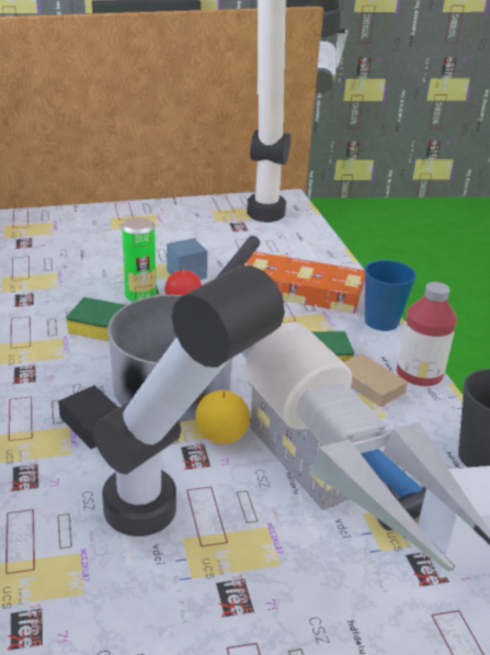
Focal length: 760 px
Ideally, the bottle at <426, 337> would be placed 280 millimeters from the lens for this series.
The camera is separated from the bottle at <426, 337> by 1041 millimeters.
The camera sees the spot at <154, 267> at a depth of 1210 millimeters.
